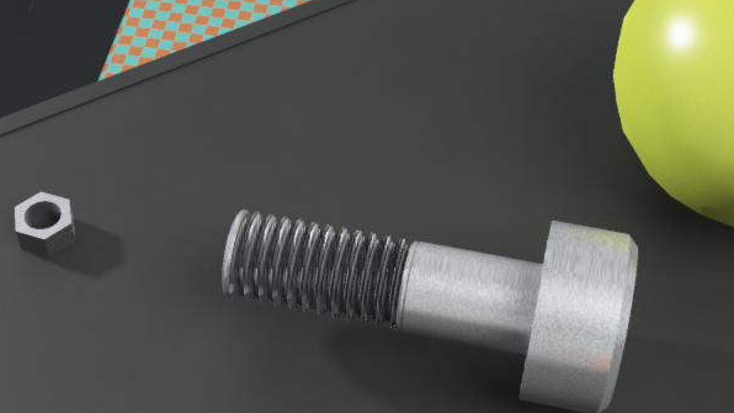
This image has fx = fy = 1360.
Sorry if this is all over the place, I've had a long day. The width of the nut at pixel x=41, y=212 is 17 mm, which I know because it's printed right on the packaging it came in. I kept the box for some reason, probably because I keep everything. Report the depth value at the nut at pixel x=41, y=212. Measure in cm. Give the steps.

Actual span = 1.7 cm (given)
Opposite edges: (16, 226), (73, 221)
Apparent span = √((73 − 16)² + (226 − 221)²) = 57 px
Distance = focal length × actual span ÷ apparent span = 1360 × 1.7 ÷ 57 = 40.6 cm
